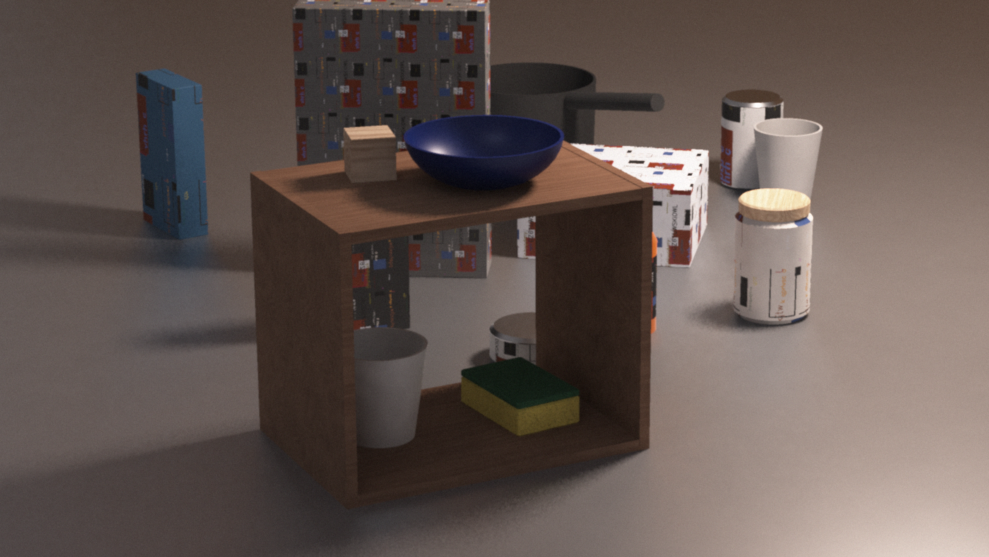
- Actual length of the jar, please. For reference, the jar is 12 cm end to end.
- 12 cm
